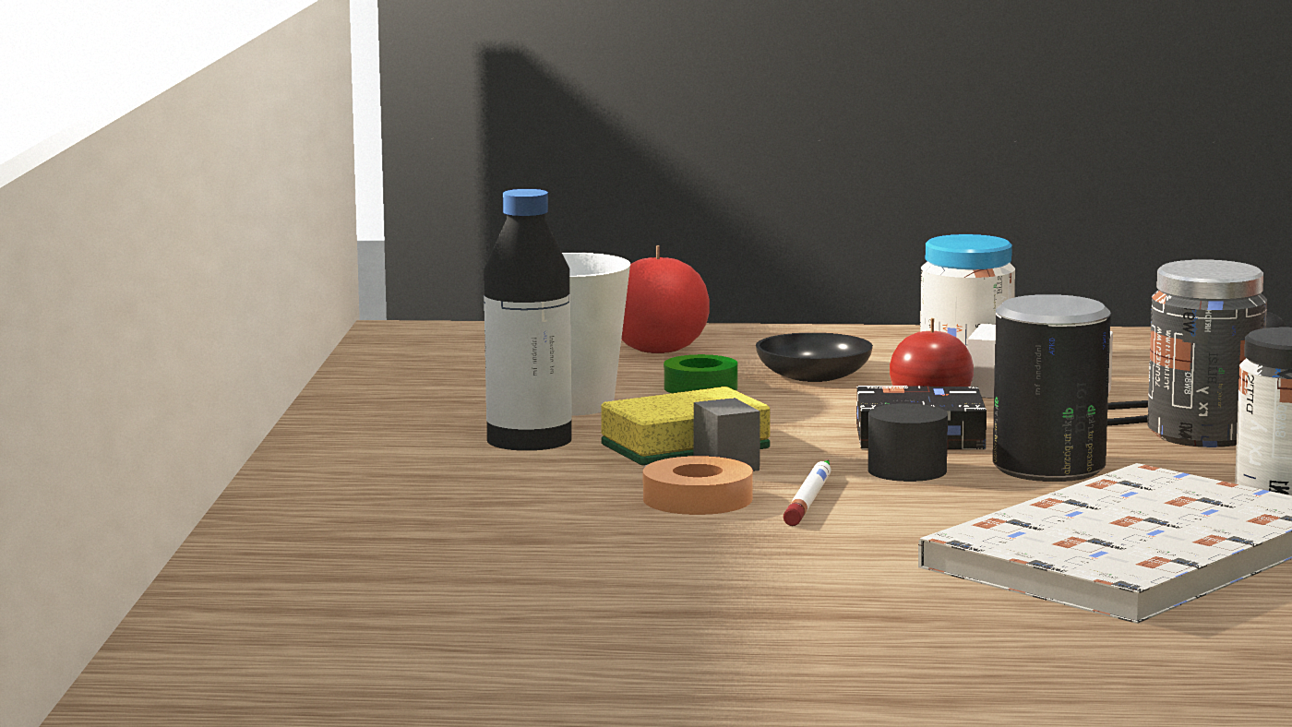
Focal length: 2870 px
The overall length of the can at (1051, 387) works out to 0.12 m.
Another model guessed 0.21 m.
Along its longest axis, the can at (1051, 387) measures 0.12 m.
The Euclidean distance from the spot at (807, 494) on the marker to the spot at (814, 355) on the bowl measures 0.39 m.
